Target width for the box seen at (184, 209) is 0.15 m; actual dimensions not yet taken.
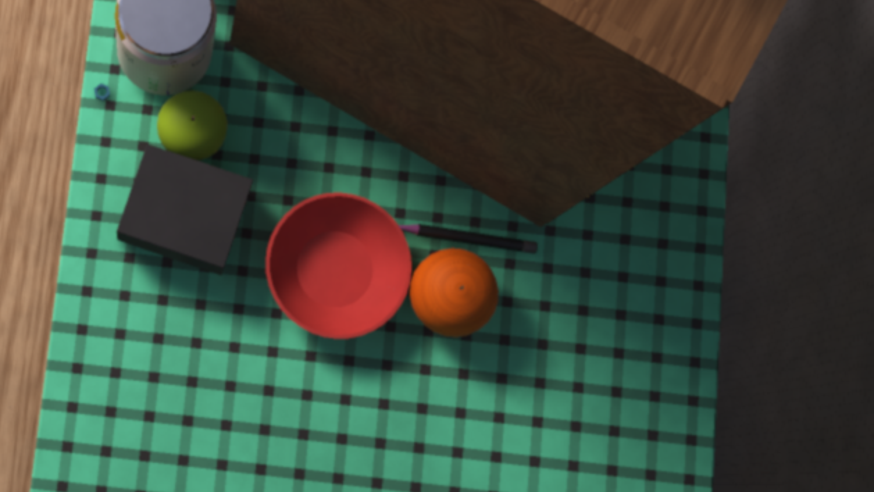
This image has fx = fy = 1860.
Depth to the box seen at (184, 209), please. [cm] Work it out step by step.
Real size ≈ 9.2 cm
Opposite edges: (131, 191), (236, 227)
Size in the image = √((236 - 131)² + (227 - 191)²) = 111 px
Depth = focal length · real size / size in the image = 1860 · 9.2 / 111 = 154.2 cm
